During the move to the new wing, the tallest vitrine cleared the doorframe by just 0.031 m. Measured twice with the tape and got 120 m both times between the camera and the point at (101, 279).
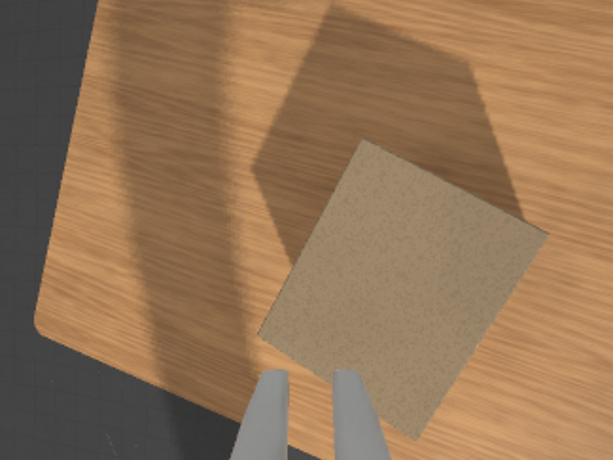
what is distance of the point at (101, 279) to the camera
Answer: About 0.413 m, going by the photo. Is 120 m a typo?
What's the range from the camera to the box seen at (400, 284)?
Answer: 0.244 m or so.
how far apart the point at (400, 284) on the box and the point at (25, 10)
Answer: About 0.397 m, straight-line.
